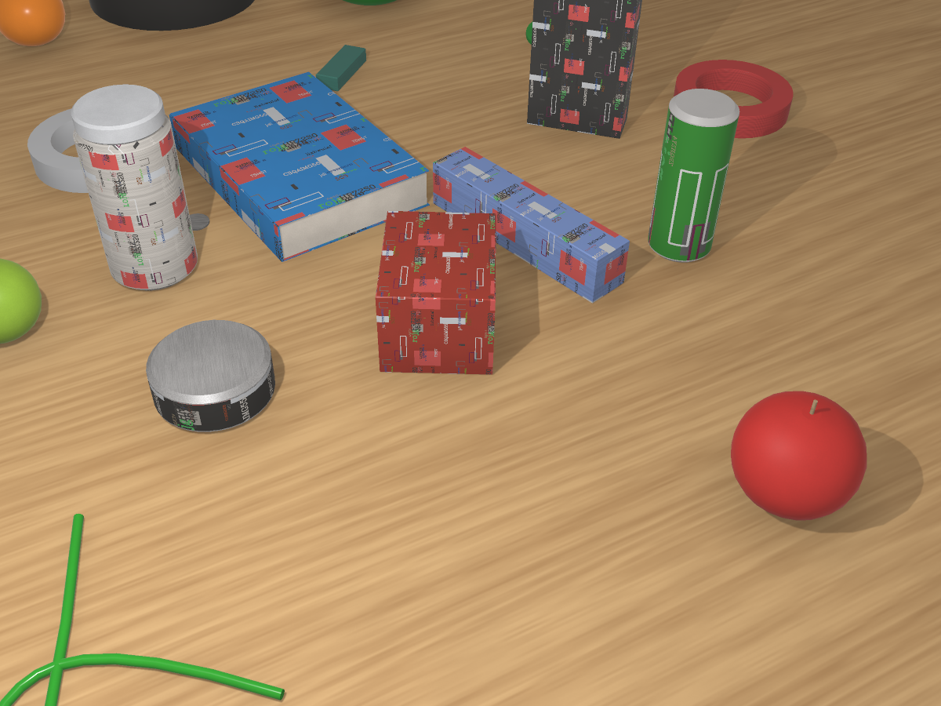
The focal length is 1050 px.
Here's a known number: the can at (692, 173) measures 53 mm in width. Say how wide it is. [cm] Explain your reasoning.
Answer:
Real size = 5.3 cm (given)
Answer: 5.3 cm
